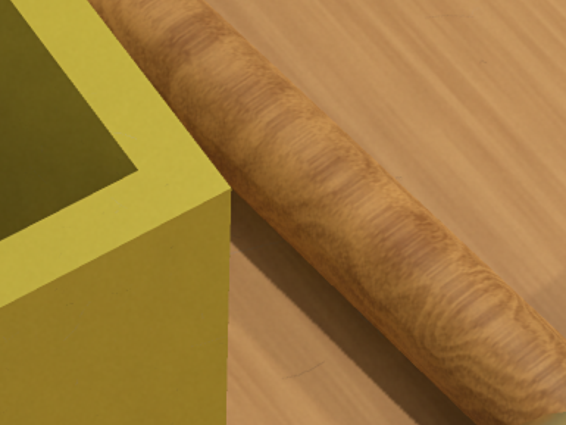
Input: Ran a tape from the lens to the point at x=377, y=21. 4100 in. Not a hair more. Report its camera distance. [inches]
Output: I think there's been a mix-up: it looks like 31.9 in, not 4100 in.
